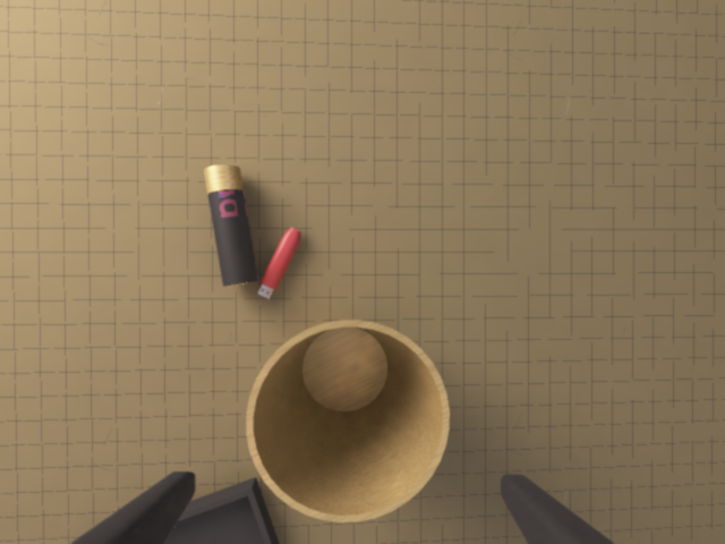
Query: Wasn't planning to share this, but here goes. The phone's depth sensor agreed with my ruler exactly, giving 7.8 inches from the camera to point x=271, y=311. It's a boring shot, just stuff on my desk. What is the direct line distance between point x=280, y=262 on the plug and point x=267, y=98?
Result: 3.4 inches
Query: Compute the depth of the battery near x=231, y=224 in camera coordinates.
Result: 7.1 inches.
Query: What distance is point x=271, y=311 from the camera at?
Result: According to the information above, 7.8 inches.
